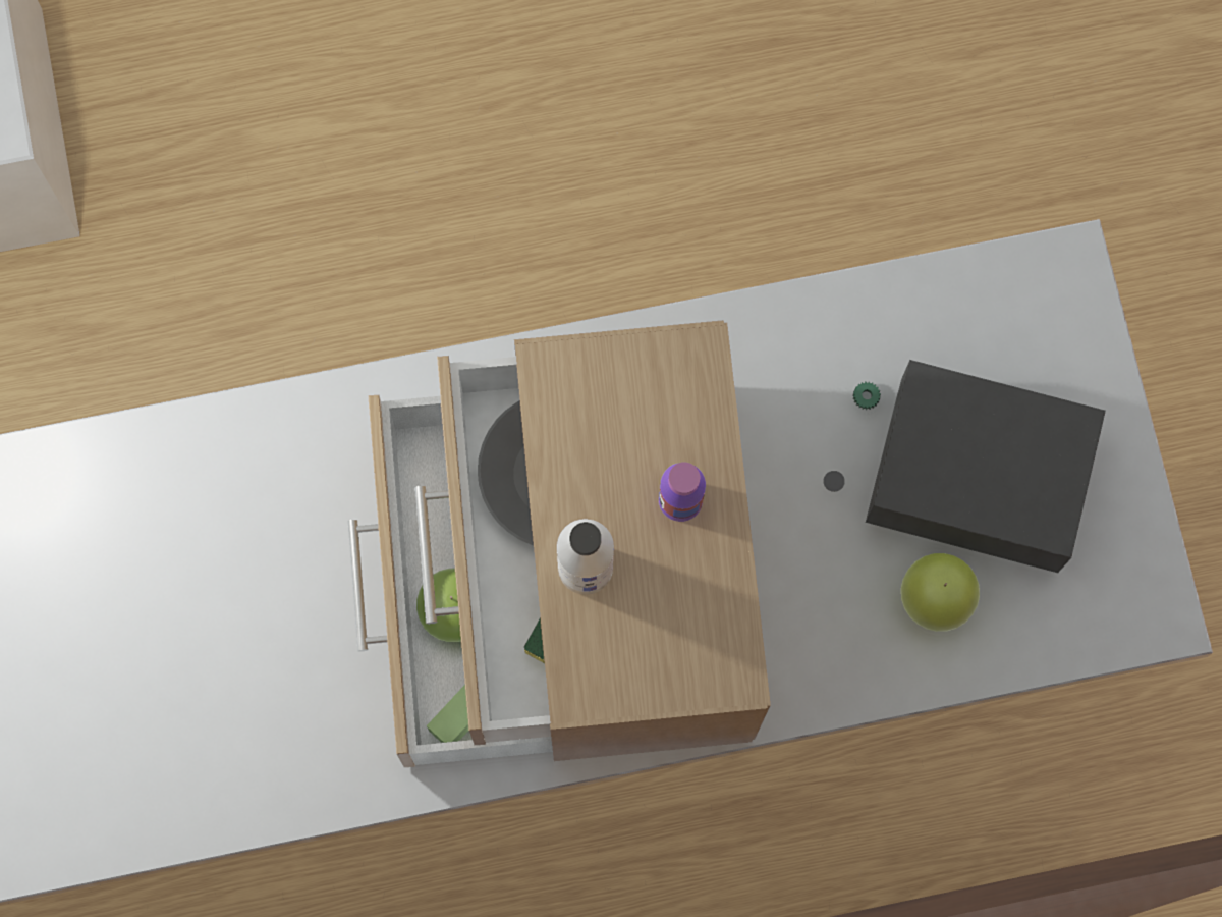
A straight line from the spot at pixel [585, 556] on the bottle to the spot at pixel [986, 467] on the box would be 54cm long.
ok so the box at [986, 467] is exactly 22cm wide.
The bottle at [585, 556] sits 251cm from the camera.
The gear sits 294cm from the camera.
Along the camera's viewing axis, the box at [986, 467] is 284cm out.
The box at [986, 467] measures 22cm across.
